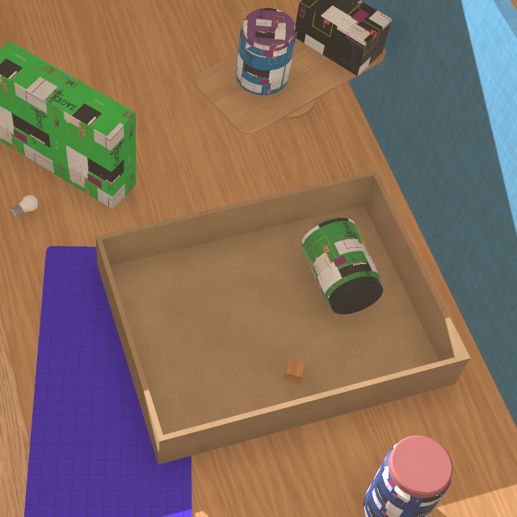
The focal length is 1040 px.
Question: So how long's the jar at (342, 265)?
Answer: about 0.13 m

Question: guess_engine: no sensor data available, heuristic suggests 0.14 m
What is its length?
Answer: about 0.13 m

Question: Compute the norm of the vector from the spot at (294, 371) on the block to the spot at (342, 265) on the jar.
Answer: about 0.15 m

